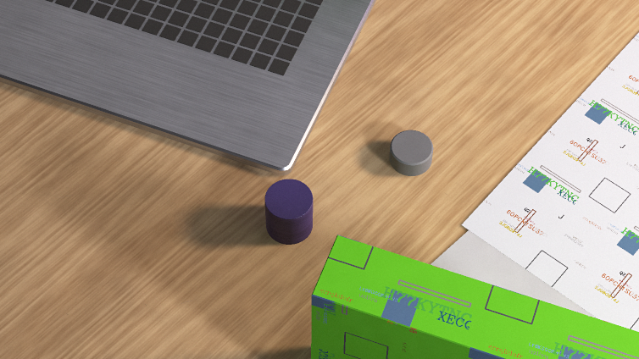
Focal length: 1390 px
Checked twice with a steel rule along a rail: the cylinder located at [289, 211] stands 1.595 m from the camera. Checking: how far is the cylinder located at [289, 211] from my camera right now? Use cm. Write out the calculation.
Depth = 159.5 cm (as stated)
So the depth is 159.5 cm.
